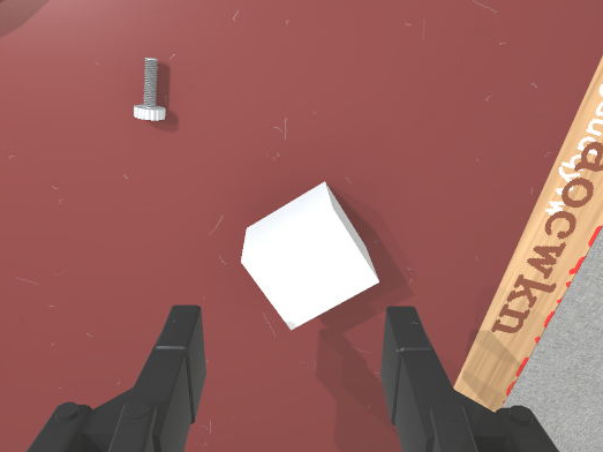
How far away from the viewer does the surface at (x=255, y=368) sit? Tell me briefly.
It's roughly 25.2 centimeters from the lens.
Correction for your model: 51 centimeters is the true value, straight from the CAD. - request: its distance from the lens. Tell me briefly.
It's 51 centimeters away.
